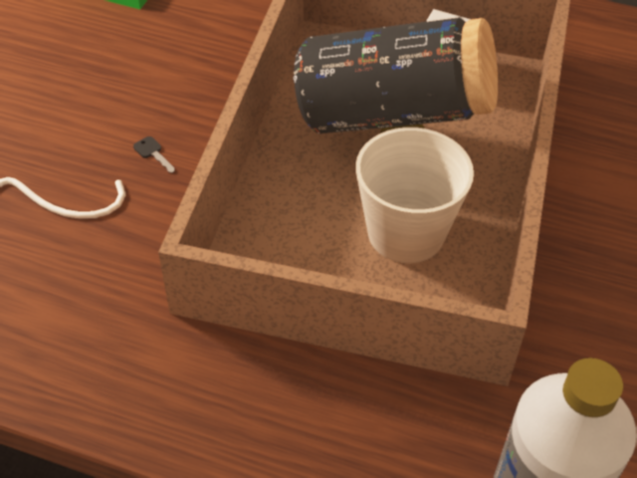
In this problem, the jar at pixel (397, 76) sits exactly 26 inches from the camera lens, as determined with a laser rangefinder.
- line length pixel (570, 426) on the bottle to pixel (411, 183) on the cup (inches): 10.5
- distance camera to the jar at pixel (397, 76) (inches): 26
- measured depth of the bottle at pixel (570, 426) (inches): 18.6
